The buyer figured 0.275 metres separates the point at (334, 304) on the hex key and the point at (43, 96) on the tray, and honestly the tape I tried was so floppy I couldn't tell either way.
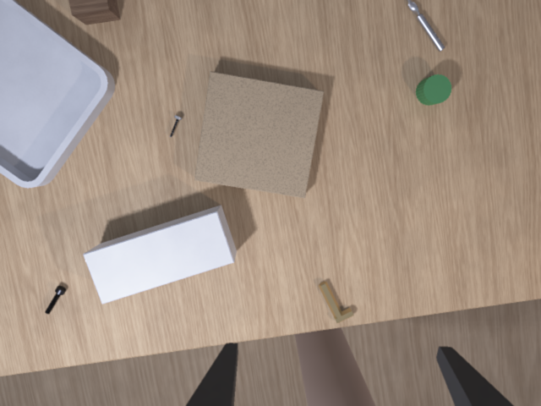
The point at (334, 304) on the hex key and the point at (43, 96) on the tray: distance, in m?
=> Looks like 0.341 metres.
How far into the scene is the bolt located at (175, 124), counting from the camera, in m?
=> It's about 0.421 metres away.
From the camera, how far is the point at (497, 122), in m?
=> Around 0.433 metres.
